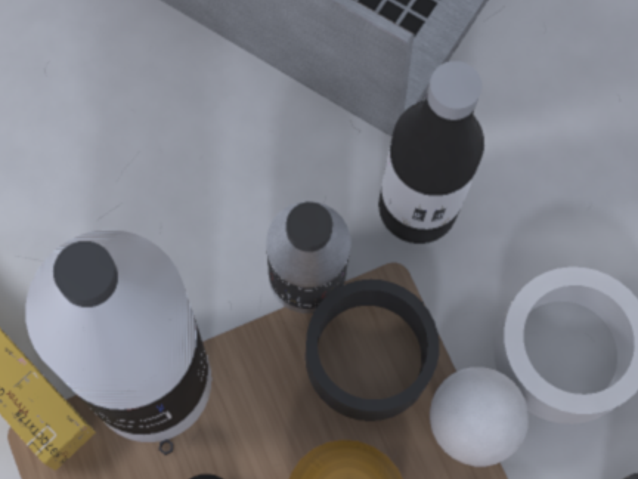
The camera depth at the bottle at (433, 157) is 31 in.
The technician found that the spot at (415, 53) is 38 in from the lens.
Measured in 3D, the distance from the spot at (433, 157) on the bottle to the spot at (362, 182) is 7 in.
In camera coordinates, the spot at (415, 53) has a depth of 38 in.
